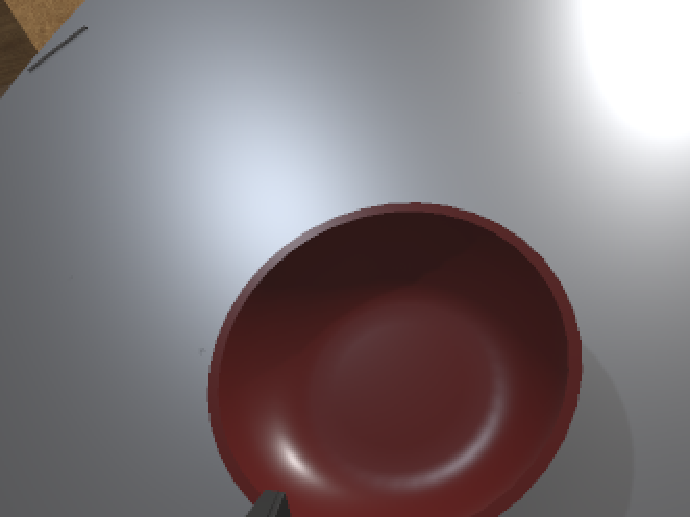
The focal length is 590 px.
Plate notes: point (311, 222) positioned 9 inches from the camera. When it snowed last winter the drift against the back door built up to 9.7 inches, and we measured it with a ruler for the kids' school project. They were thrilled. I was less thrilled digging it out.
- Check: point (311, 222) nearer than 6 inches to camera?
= no
